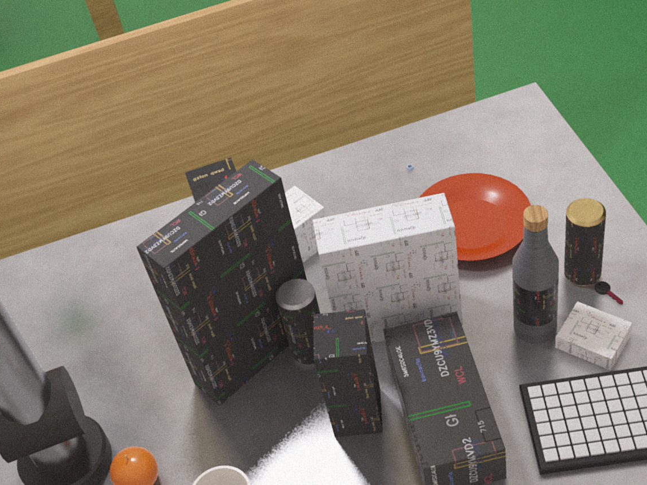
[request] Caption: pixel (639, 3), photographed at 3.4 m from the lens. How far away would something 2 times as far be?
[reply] That would be 6.8 m.
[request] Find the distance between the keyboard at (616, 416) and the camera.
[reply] The camera is 1.31 m from the keyboard at (616, 416).
